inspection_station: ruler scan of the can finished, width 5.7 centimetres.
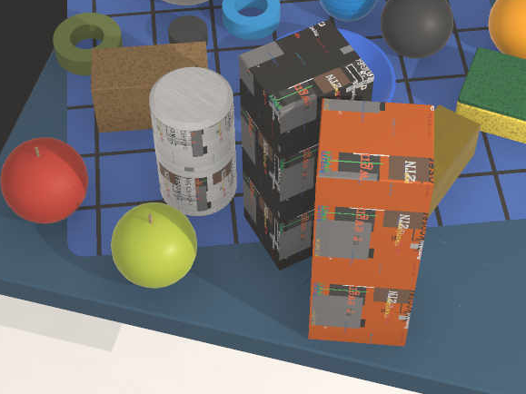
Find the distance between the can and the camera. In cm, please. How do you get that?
True span = 5.7 cm (as stated)
Edge pixels: (155, 143), (235, 139)
Apparent span = √((235 - 155)² + (143 - 139)²) = 80 px
Focal length ≈ 1180 px
Distance from the camera = focal length · true span / apparent span = 1180 · 5.7 / 80 = 84.1 cm
